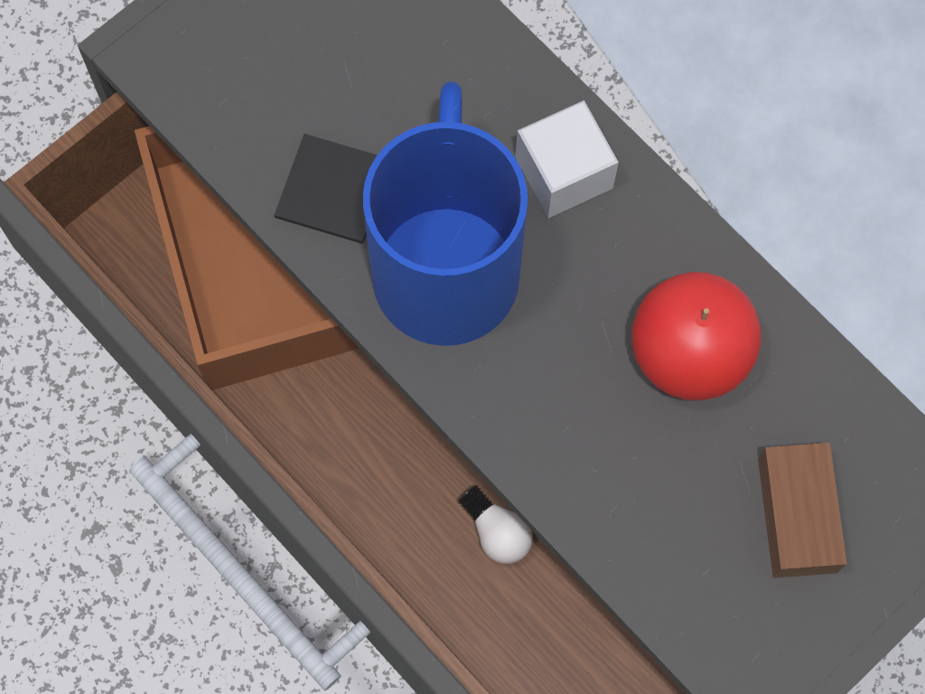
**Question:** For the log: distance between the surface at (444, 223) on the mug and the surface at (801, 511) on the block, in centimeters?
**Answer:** approximately 22.1 centimetres

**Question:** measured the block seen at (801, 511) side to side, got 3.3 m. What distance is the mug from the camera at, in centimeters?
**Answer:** approximately 92.9 centimetres

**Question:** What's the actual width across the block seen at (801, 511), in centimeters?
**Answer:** 3.3 m can't be right. It looks like about 3.3 centimetres.

